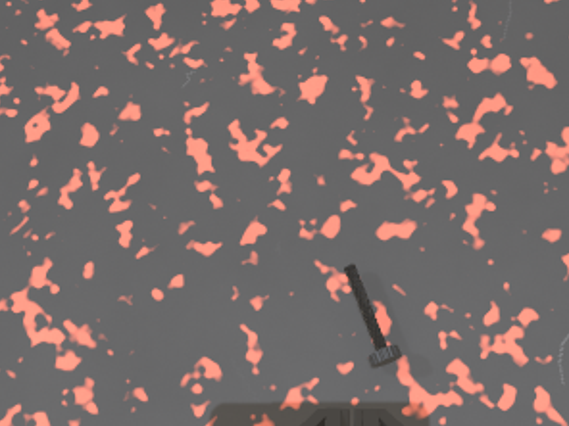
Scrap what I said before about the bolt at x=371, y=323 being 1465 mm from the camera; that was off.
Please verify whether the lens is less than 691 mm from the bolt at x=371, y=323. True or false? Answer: true
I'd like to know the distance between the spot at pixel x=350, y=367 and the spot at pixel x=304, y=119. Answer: Just about 86 mm.
